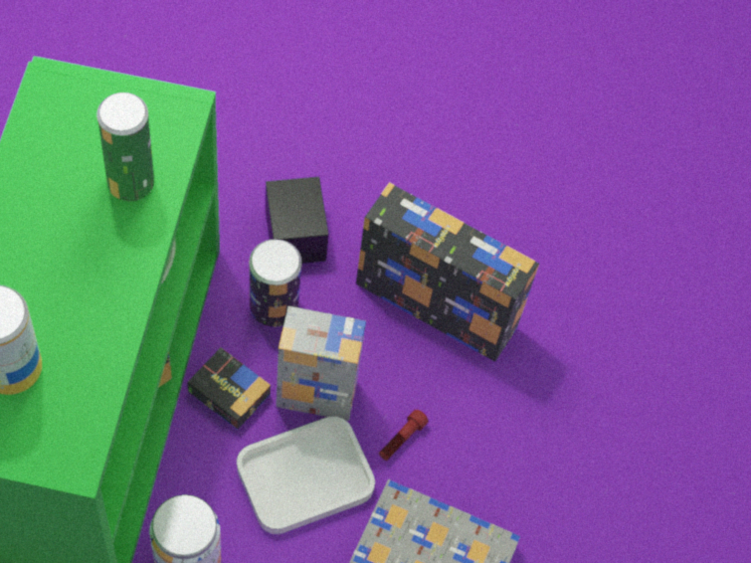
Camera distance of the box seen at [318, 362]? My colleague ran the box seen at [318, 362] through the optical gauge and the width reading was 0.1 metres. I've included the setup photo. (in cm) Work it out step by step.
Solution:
Real span = 10.0 cm, as given
Opposite edges: (279, 355), (357, 370)
Span in the image = sqrt((357 - 279)^2 + (370 - 355)^2) = 79 px
Focal length: about 1530 px
Depth = focal length * real span / span in the image = 1530 * 10.0 / 79 = 193.7 cm
